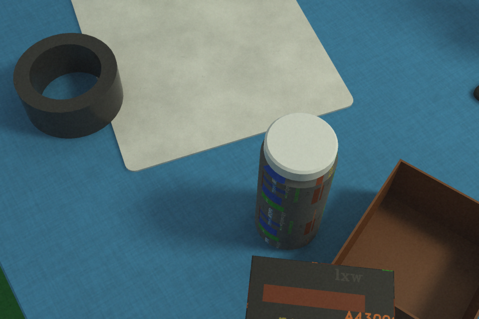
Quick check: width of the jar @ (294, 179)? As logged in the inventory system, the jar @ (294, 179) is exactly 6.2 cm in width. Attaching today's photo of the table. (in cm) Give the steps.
Actual span: about 6.2 cm (from the question)
Answer: 6.2 cm
